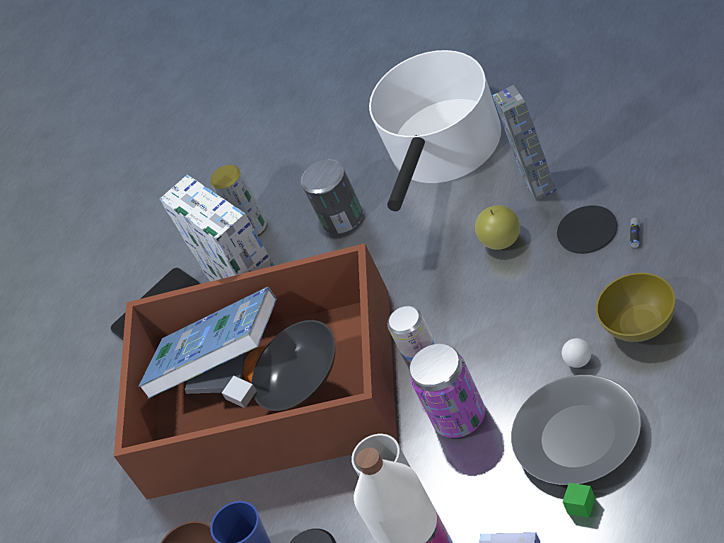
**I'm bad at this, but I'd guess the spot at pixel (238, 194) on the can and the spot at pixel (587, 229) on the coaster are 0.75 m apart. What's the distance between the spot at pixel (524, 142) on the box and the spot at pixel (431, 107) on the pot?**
0.34 m

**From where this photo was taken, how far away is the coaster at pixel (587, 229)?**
2.61 m

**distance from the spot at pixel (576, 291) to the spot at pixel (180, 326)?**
0.64 m

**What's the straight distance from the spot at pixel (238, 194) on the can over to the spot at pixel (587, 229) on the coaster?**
0.58 m

